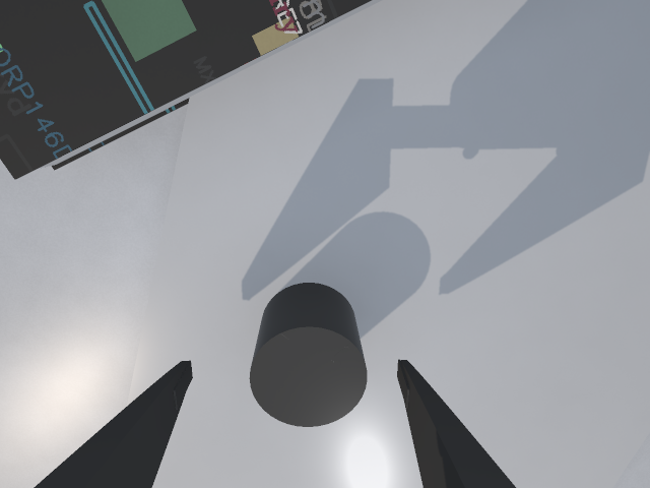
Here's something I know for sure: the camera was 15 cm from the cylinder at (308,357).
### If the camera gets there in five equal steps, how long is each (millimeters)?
30 millimetres

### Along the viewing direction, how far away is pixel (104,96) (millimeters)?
137 millimetres

